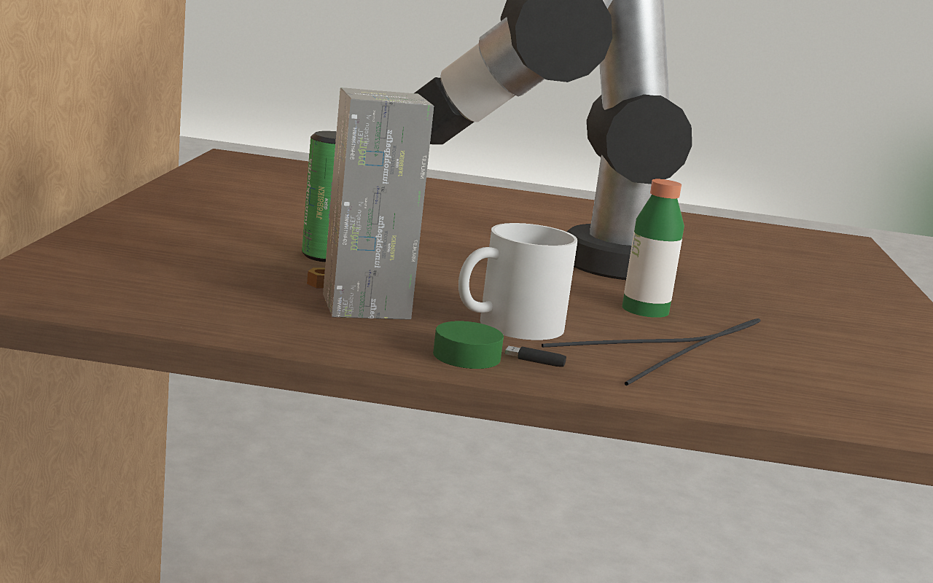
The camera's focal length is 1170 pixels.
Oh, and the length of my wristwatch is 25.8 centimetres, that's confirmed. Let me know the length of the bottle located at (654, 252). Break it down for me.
Depth ≈ 118.7 cm
Endpoints: (644, 315), (667, 180)
Size in the image = √((667 − 644)² + (315 − 180)²) = 137 px
Physical size = depth × size in the image ÷ focal length = 118.7 × 137 ÷ 1170 = 13.9 cm
